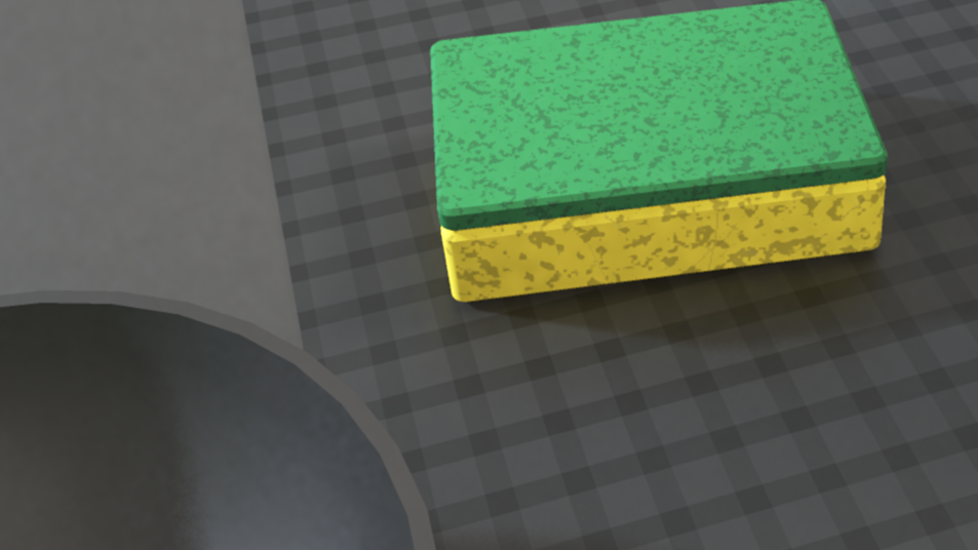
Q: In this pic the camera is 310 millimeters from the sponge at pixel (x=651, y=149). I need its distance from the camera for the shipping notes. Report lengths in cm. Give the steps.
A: Distance from the camera ≈ 31.0 cm (as stated)
So the depth is 31.0 cm.
